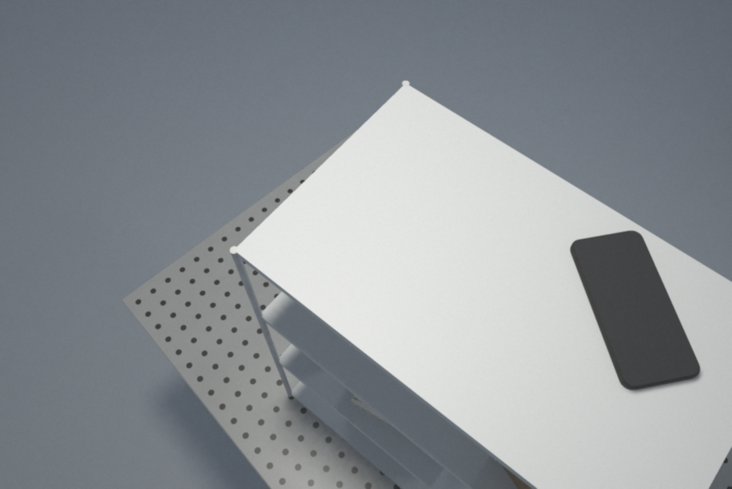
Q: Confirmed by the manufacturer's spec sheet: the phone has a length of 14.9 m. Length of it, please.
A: That 14.9 m doesn't fit this picture. I'd estimate 14.9 centimetres.
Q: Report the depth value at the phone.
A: 61.1 centimetres.
